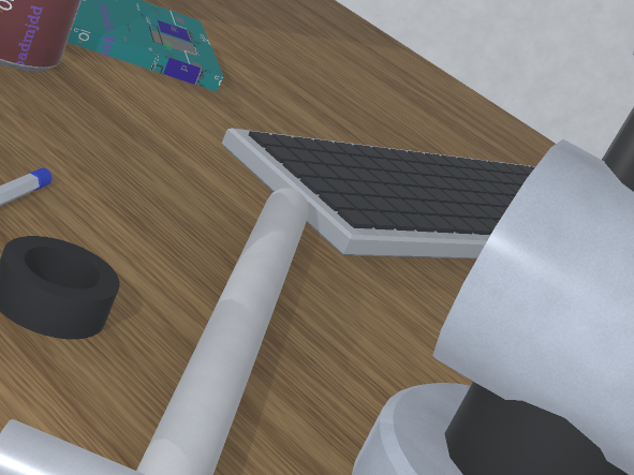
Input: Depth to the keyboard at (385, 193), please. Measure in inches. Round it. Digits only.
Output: 30
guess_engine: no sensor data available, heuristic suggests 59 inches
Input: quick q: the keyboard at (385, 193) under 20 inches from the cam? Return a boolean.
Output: false
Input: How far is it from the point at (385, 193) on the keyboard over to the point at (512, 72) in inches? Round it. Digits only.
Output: 141
